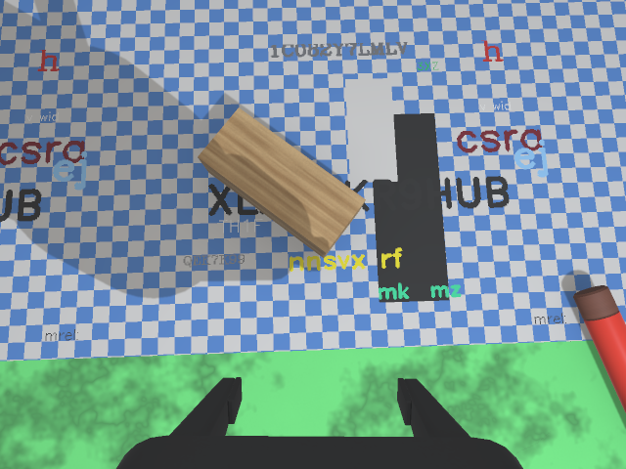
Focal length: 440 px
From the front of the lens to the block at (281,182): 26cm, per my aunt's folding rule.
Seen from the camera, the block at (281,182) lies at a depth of 26cm.
